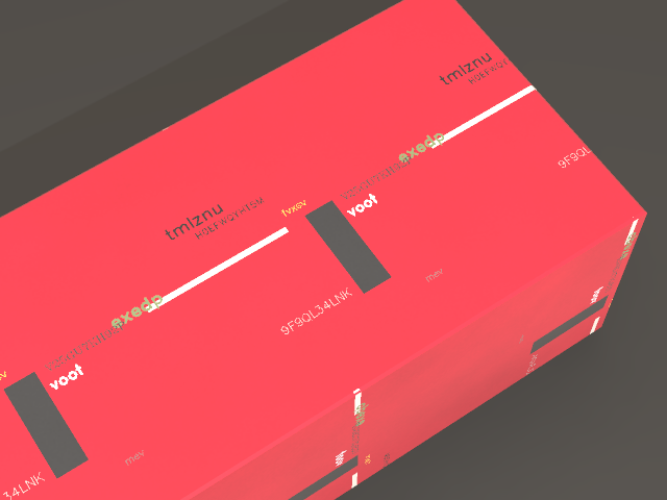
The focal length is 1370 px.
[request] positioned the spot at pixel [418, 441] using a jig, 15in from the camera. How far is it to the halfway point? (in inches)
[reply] That would be 7.5in.
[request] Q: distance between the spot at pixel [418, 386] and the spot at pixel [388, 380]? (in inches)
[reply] Taking depth into account, the spot at pixel [418, 386] and the spot at pixel [388, 380] are 0.8in apart.
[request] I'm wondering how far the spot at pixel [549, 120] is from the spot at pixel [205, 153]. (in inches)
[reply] From the spot at pixel [205, 153] to the spot at pixel [549, 120] it is 3.5in.
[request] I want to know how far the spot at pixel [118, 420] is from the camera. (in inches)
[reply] The spot at pixel [118, 420] is at a depth of 12.4in.
